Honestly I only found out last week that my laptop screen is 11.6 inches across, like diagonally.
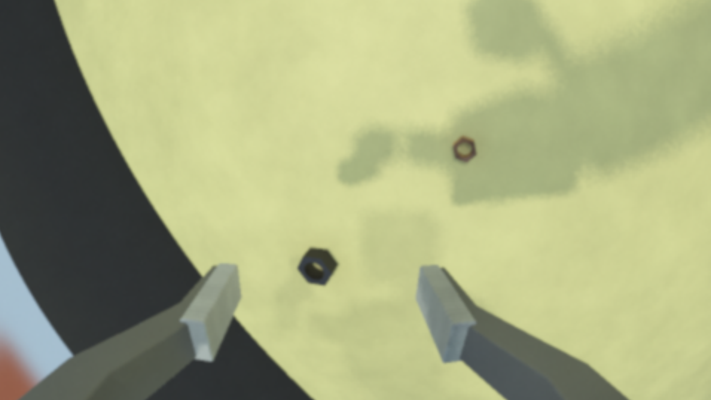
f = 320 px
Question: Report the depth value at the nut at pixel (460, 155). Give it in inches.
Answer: Around 6.9 inches

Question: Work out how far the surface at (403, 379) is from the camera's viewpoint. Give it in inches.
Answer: Around 11 inches

